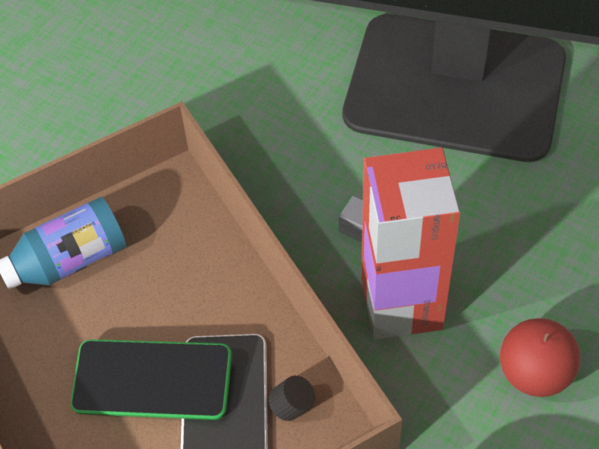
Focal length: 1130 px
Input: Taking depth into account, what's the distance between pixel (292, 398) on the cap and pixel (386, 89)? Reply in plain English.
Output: 385mm or so.
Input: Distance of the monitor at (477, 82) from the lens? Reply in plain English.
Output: Estimated at 1212mm.
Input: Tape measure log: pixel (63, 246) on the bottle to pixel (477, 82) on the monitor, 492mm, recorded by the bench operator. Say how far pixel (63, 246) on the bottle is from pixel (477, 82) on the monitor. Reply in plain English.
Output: 492mm, as you mentioned.
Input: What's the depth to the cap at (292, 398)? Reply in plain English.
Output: The camera is 1026mm from the cap at (292, 398).
